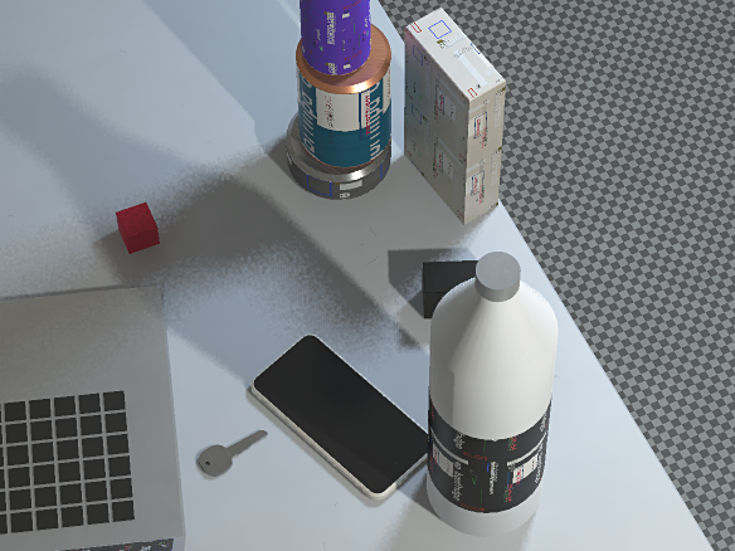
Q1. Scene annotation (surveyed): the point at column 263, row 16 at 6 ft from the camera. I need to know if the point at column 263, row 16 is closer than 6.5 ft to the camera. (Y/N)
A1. Y

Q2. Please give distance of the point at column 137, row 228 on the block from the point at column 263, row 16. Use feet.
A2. 0.6 ft

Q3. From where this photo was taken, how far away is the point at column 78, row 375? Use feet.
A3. 5.5 ft

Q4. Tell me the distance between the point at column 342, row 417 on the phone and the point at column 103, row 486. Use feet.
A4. 0.5 ft

